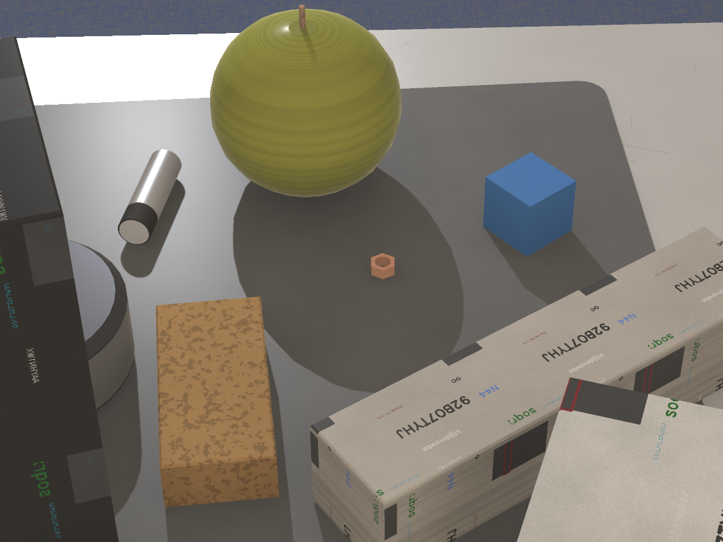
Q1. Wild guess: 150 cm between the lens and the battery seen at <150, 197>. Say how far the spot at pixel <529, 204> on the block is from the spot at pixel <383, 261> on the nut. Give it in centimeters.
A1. 6.5 cm

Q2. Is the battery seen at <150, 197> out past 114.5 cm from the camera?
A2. no

